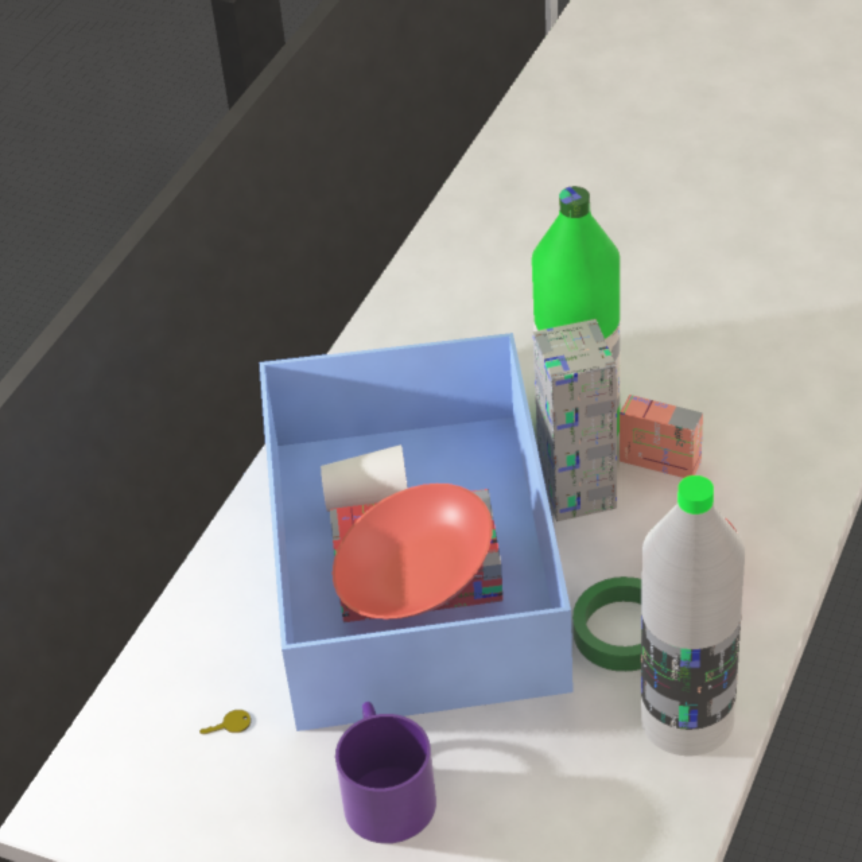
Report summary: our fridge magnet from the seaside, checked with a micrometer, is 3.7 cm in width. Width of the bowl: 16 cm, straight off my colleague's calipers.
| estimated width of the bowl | 16 cm |
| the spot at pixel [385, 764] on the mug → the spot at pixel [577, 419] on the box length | 38 cm |
